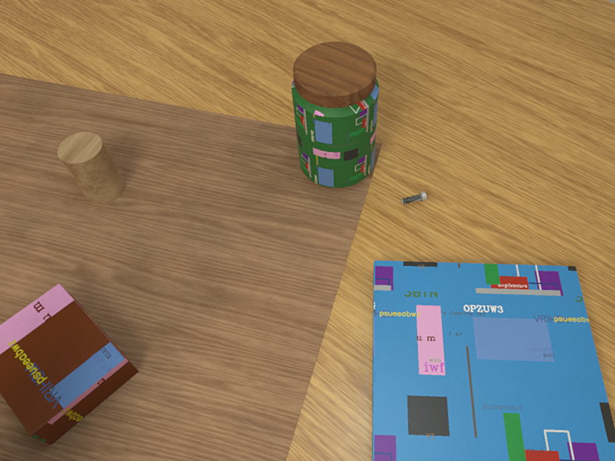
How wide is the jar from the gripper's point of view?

6.7 cm

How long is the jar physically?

12.1 cm

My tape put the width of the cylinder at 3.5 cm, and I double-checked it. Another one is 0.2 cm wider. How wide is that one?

3.7 cm

